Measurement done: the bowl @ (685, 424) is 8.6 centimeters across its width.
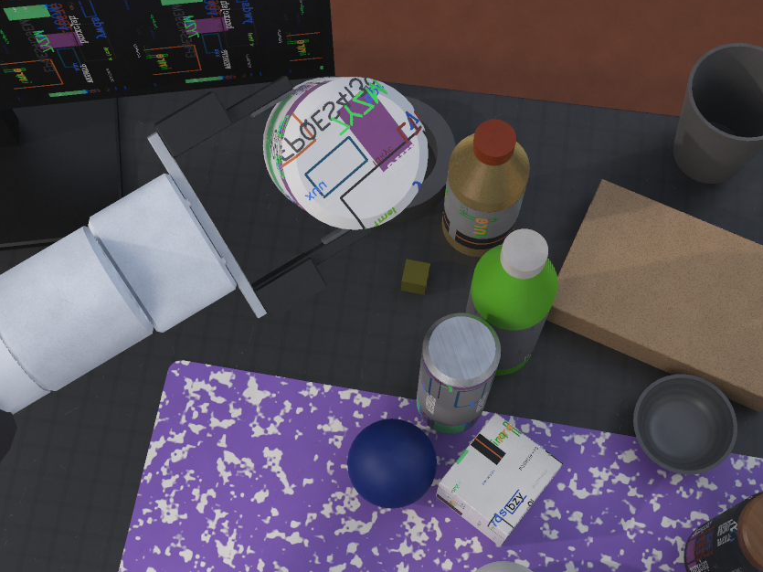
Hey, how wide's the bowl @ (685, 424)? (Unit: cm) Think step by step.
Actual size = 8.6 cm (your figure)
There's nothing to calculate: the width is 8.6 cm.
